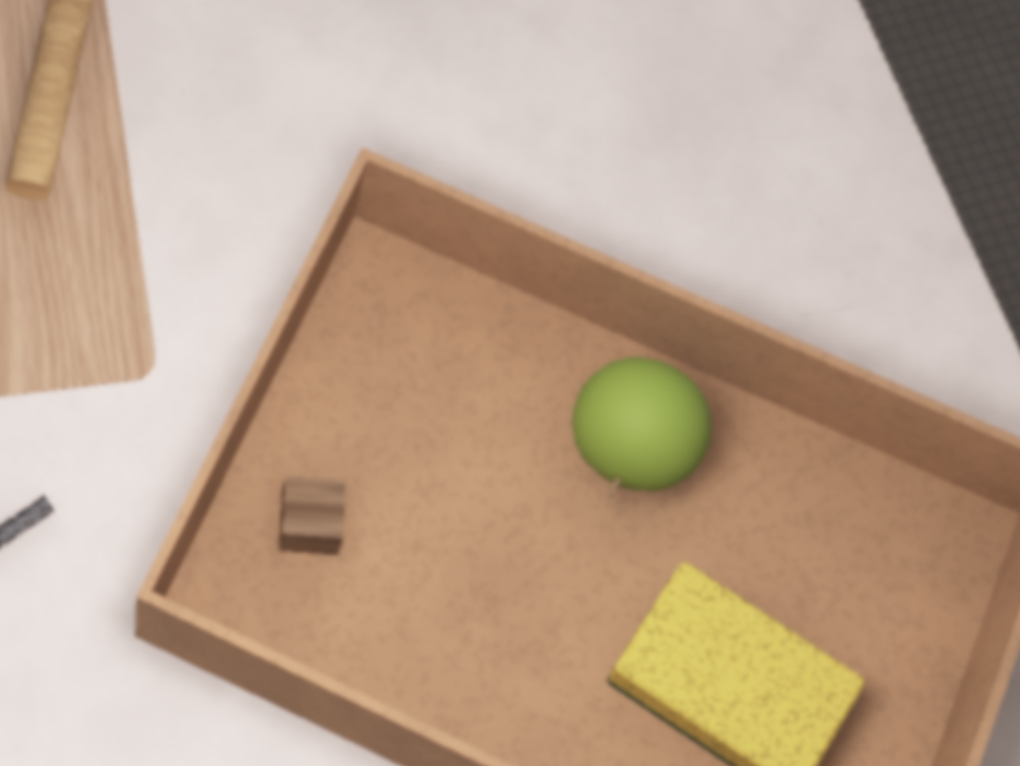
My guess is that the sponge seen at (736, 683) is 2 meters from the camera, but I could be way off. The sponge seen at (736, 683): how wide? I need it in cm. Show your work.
Depth ≈ 121.5 cm
Edge pixels: (697, 743), (777, 620)
Span in pixels = √((777 − 697)² + (743 − 620)²) = 147 px
Focal length ≈ 2520 px
Actual span = depth × span in pixels ÷ focal length = 121.5 × 147 ÷ 2520 = 7.1 cm
